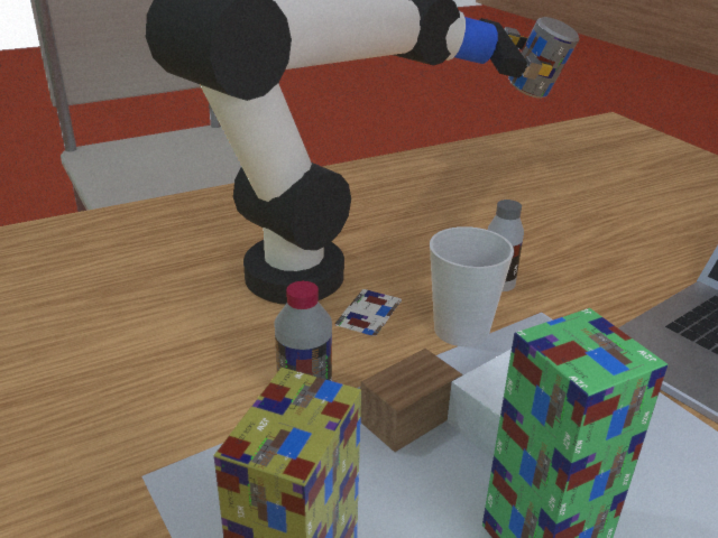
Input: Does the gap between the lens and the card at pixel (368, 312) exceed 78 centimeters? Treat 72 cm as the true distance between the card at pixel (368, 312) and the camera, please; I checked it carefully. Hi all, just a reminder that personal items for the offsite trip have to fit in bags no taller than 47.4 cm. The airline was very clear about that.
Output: no
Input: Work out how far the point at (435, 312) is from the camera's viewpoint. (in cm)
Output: approx. 67.4 centimeters
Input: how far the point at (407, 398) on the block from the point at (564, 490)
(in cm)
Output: approx. 16.6 centimeters
